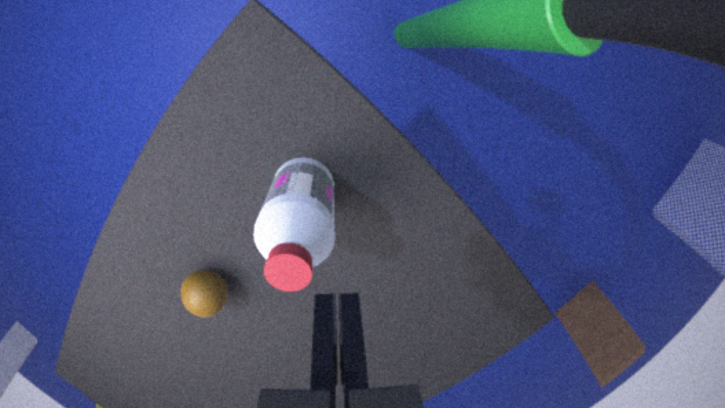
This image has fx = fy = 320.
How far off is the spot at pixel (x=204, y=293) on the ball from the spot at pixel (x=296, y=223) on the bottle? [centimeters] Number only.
18.1
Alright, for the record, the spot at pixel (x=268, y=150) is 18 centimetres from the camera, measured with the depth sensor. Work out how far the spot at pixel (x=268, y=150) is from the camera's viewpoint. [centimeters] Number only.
18
